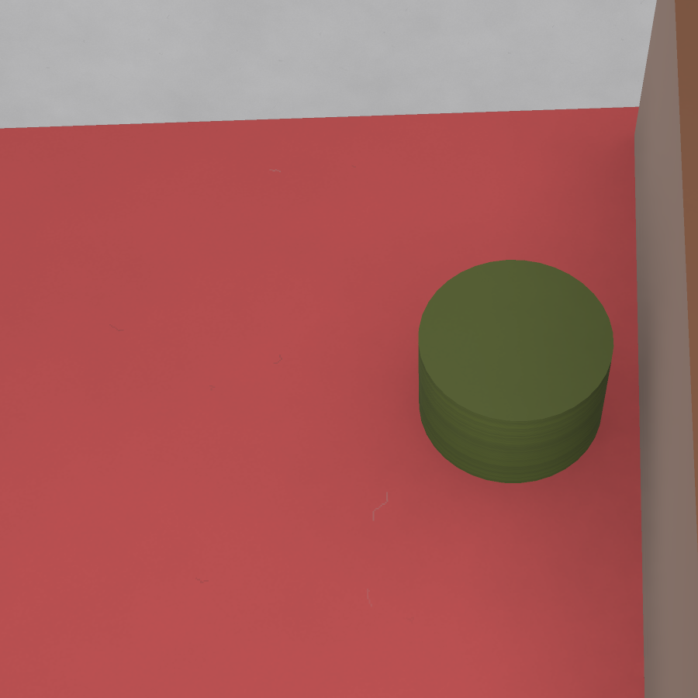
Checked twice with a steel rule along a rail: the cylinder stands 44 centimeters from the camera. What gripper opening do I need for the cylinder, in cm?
5.6 centimeters
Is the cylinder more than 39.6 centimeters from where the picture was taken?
yes
